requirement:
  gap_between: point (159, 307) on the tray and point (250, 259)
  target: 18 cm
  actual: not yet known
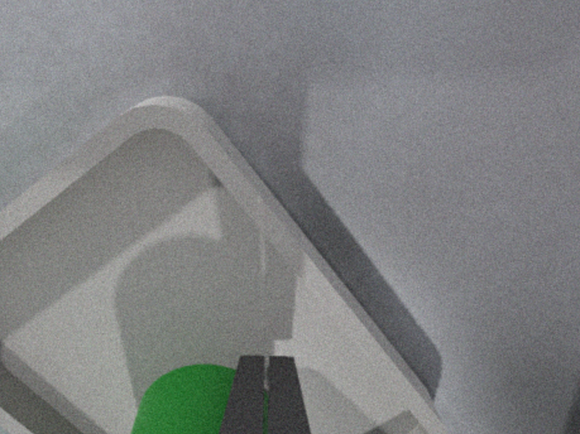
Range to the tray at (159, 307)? 11.9 cm
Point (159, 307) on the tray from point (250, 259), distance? 2.7 cm
